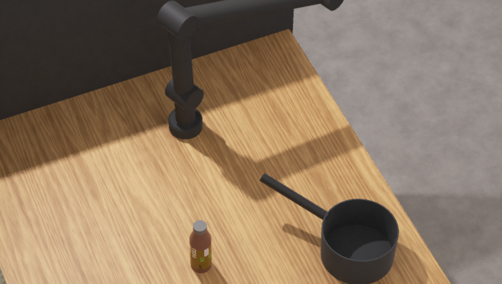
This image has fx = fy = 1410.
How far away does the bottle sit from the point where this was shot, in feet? The bottle sits 10ft from the camera.
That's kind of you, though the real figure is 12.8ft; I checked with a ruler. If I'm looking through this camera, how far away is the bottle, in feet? The distance between the lens and the bottle is 12.8ft.
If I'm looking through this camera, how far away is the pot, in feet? Measured from the camera, the pot is 13.4ft away.
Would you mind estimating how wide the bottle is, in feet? Measured across, the bottle comes to 0.2ft.
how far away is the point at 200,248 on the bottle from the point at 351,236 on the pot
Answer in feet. The 3D distance between the point at 351,236 on the pot and the point at 200,248 on the bottle comes to 1.5ft.
